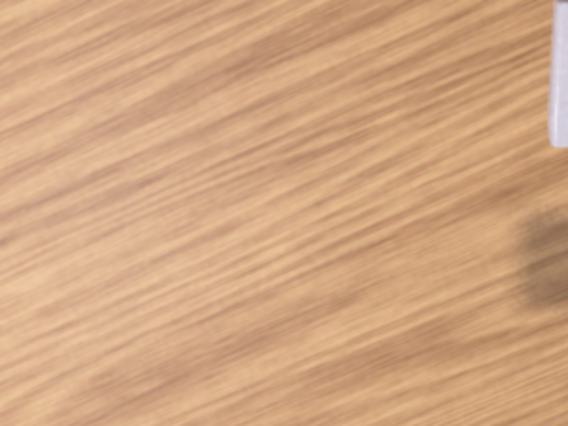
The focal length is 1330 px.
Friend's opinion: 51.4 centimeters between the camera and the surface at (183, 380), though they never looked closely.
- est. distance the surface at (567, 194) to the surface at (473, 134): 3.2 centimeters
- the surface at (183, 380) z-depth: 39.2 centimeters
